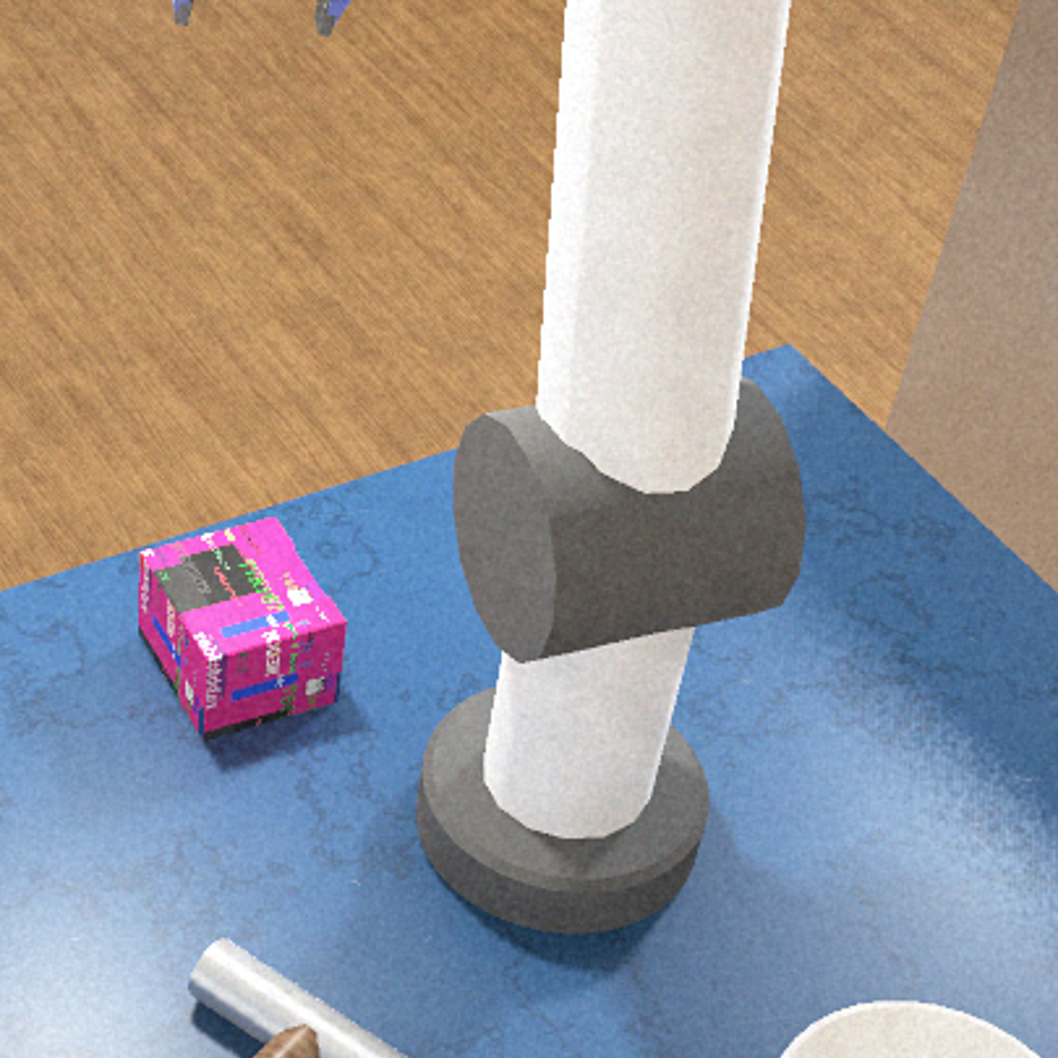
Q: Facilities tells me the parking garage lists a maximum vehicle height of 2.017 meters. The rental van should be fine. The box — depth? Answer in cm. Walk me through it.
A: True size: about 8.6 cm
Endpoints: (153, 652), (331, 600)
Size in pixels = sqrt((331 - 153)^2 + (652 - 600)^2) = 185 px
Focal length: about 2340 px
Depth = focal length * true size / size in pixels = 2340 * 8.6 / 185 = 108.8 cm
